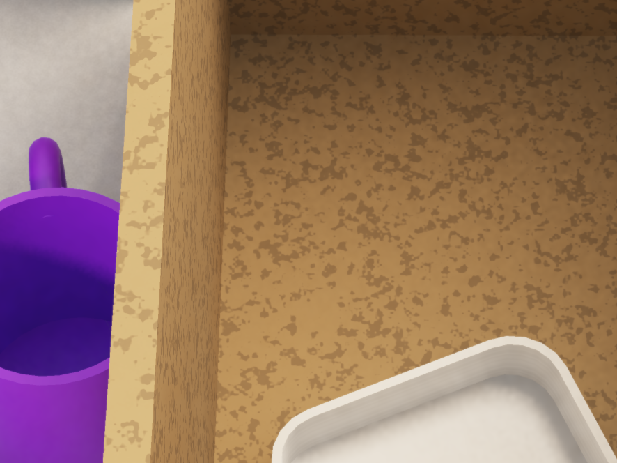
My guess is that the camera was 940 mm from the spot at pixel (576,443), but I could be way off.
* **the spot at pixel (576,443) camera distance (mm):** 770
